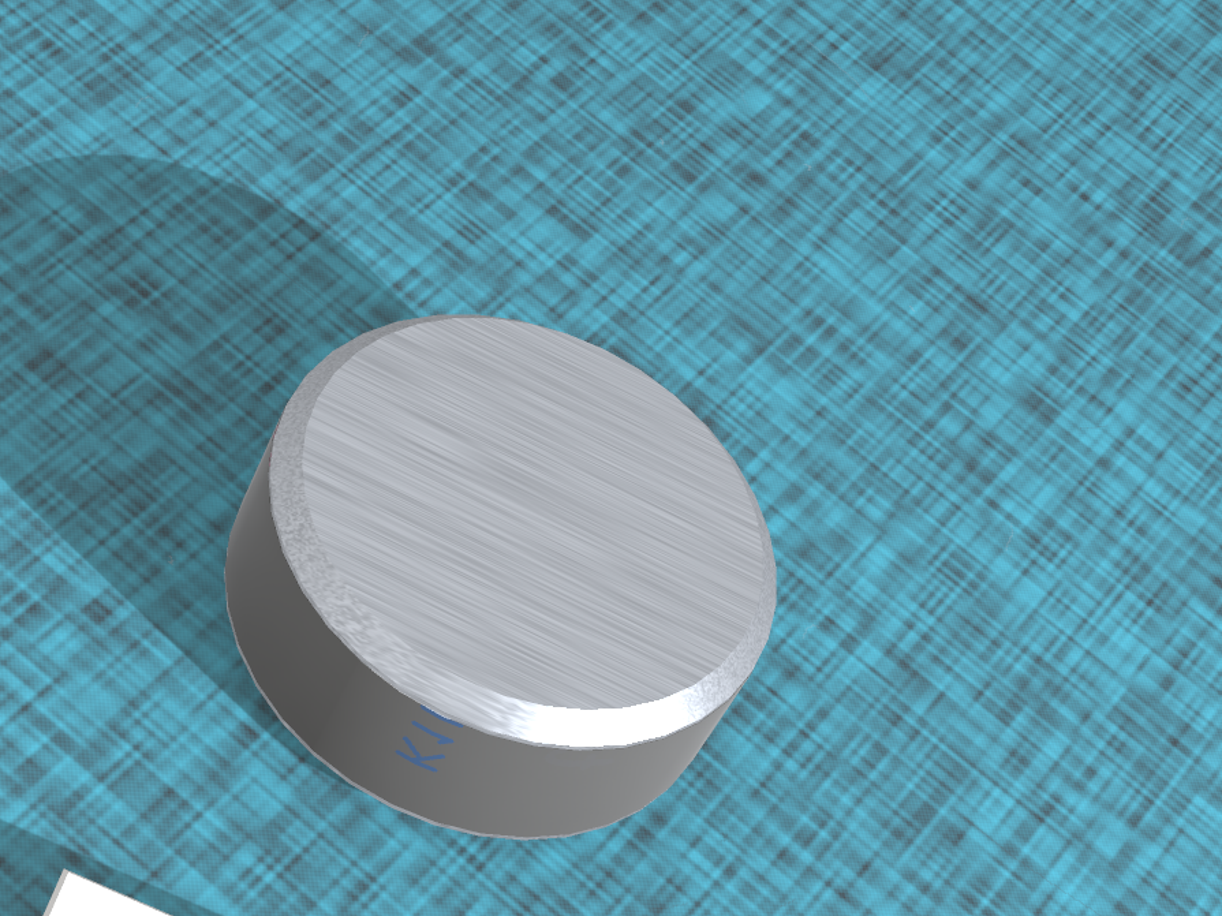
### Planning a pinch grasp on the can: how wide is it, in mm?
~82 mm

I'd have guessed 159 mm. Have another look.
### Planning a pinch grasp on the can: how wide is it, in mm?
~82 mm

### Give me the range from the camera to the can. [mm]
~531 mm

